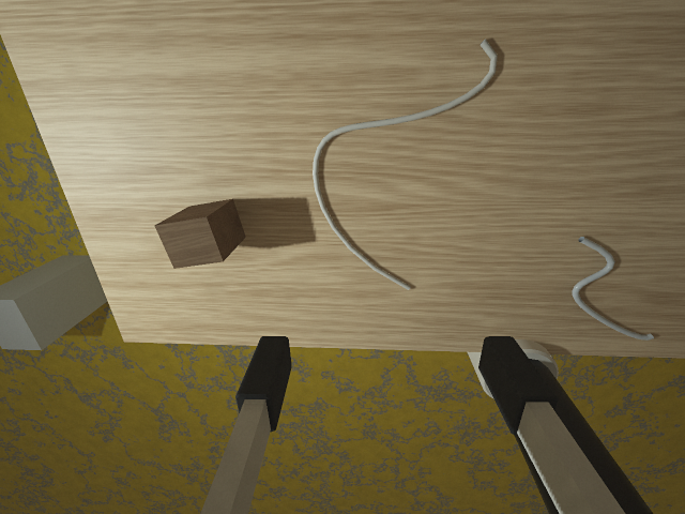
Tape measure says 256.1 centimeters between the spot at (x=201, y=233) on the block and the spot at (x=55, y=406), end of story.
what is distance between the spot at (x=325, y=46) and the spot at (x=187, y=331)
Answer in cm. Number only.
41.4
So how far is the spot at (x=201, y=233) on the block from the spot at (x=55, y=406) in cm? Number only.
256.1
